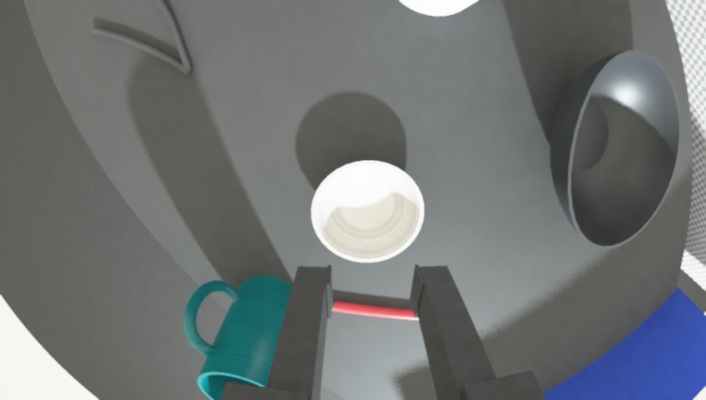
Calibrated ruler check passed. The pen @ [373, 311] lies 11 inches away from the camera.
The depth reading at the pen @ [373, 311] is 11 inches.
